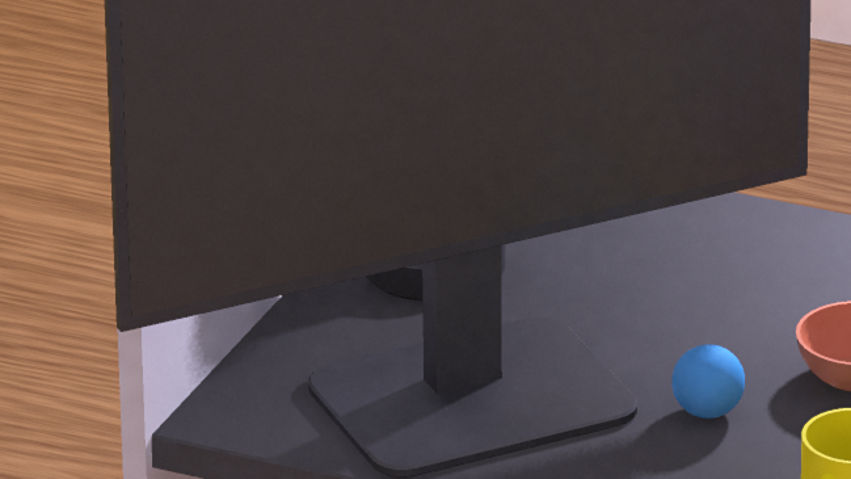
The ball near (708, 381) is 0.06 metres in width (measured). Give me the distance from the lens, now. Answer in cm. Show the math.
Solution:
True size = 6.0 cm (from the question)
Edges: (675, 397), (740, 365)
Apparent size = sqrt((740 - 675)**2 + (397 - 365)**2) = 72 px
Focal length ~ 5650 px
Distance = focal length * true size / apparent size = 5650 * 6.0 / 72 = 470.8 cm
